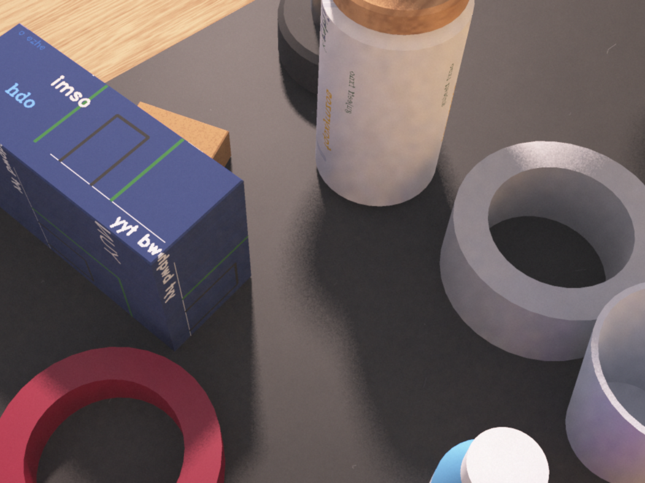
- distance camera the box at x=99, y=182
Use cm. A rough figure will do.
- Its depth is about 40 cm.
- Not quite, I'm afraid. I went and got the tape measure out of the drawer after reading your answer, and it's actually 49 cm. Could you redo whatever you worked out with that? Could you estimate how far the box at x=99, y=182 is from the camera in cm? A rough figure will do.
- I'll go with the given 49 cm.
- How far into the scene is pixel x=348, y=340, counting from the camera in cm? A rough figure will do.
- That's 57 cm.
